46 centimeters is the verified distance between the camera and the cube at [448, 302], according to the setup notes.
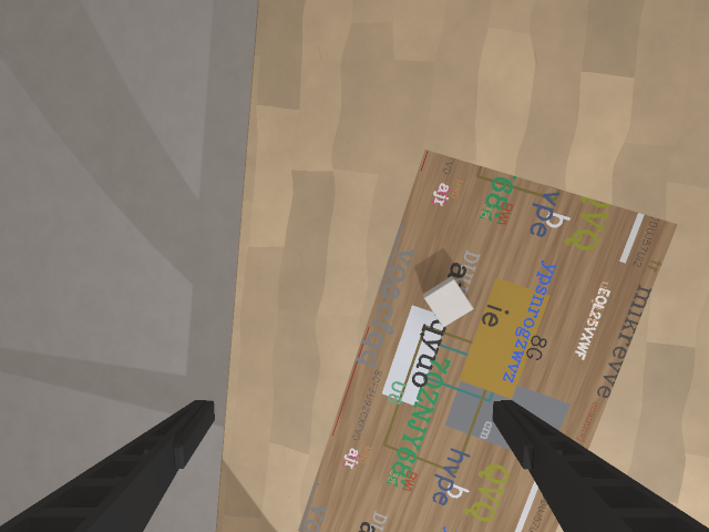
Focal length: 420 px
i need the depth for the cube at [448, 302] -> 46 centimeters
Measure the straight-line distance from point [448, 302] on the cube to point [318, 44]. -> 34.4 centimeters
